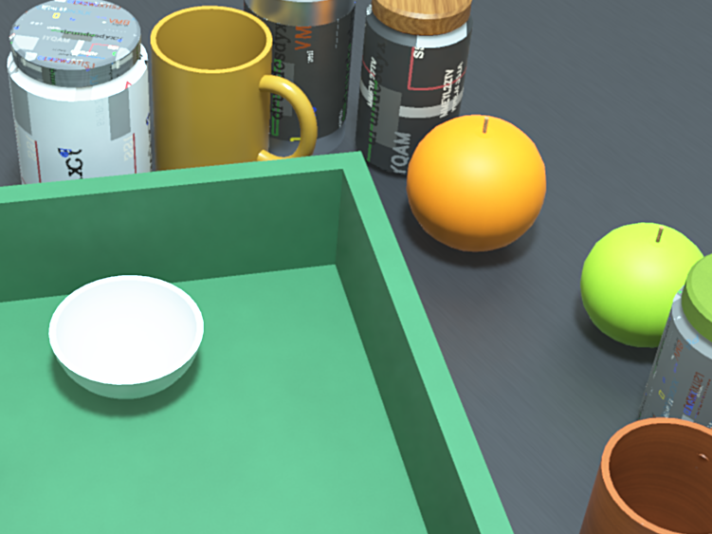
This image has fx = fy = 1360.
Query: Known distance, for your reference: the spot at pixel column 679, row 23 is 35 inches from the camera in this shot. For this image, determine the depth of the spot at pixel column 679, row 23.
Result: 35 inches
